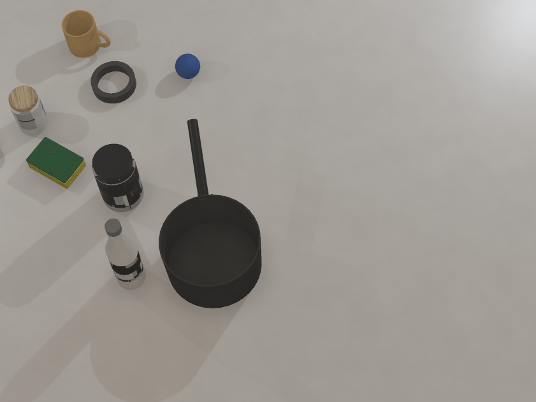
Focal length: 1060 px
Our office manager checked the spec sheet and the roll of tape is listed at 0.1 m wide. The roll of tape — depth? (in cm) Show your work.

Actual size = 10.0 cm (from the question)
Endpoints: (92, 89), (134, 75)
Size in pixels = √((134 − 92)² + (89 − 75)²) = 44 px
Distance = focal length × actual size ÷ size in pixels = 1060 × 10.0 ÷ 44 = 240.9 cm
